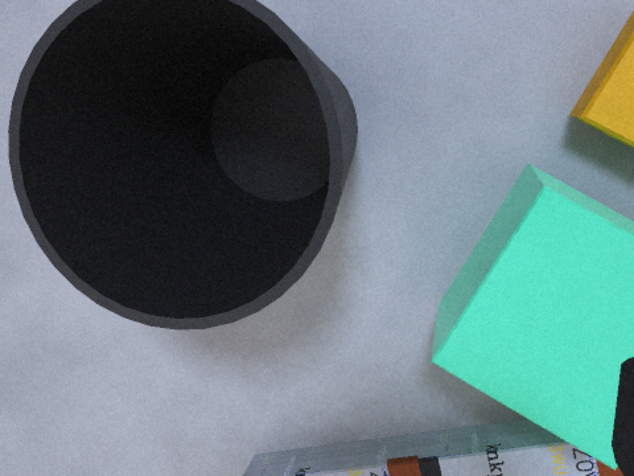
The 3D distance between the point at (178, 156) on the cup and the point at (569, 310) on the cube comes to 14 cm.
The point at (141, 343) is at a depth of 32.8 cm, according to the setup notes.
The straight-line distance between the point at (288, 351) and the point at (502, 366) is 10.9 cm.
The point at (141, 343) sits 32.8 cm from the camera.
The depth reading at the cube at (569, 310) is 22.4 cm.
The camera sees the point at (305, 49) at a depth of 17.2 cm.
